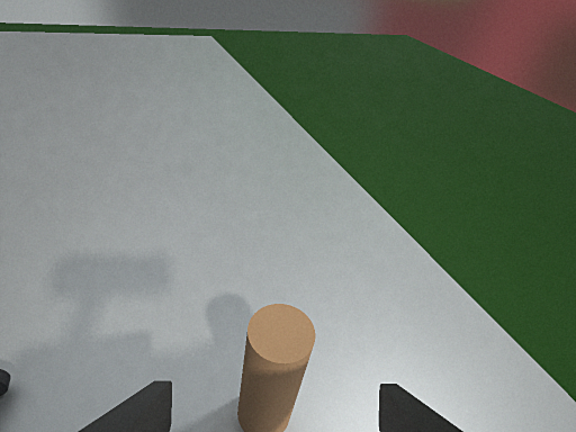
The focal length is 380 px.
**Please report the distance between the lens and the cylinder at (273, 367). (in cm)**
16

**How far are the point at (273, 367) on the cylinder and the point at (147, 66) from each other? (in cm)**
59.7

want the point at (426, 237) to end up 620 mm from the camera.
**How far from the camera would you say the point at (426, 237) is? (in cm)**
190.7

